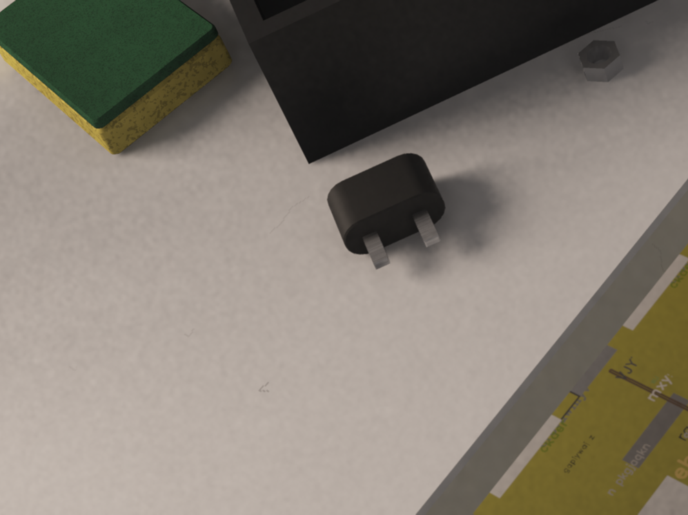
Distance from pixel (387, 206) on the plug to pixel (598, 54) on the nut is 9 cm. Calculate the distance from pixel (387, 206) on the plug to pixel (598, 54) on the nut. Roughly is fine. 9 cm.
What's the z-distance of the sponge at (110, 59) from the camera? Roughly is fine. 60 cm.
